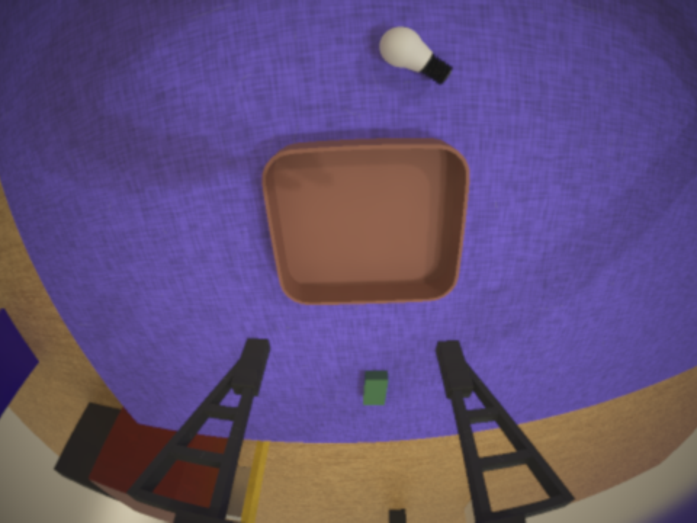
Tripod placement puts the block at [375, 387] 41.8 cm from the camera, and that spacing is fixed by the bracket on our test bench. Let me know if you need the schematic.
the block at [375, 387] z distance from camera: 41.8 cm
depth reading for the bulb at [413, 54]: 20.9 cm
